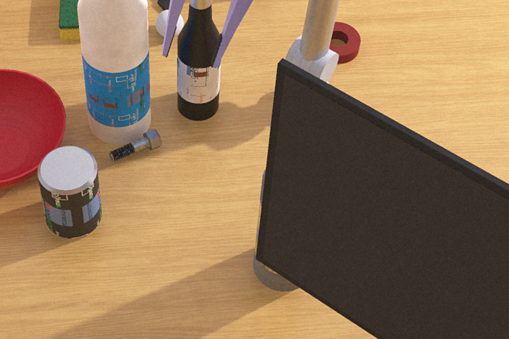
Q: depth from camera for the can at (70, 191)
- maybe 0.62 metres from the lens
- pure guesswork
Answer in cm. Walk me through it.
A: Actual size ≈ 7.1 cm
Edge pixels: (42, 196), (99, 188)
Size in the image = √((99 - 42)² + (196 - 188)²) = 58 px
Focal length ≈ 1040 px
Distance = focal length × actual size / size in the image = 1040 × 7.1 / 58 = 127.3 cm
